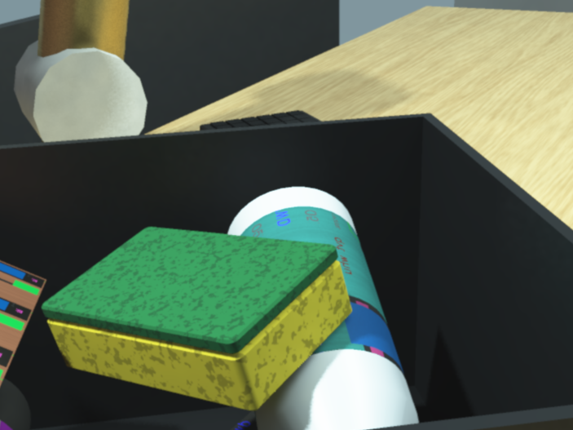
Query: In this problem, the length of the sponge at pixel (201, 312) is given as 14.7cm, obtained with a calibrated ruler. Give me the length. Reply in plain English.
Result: 14.7cm end to end.
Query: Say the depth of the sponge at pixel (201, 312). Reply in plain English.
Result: 44.2cm.
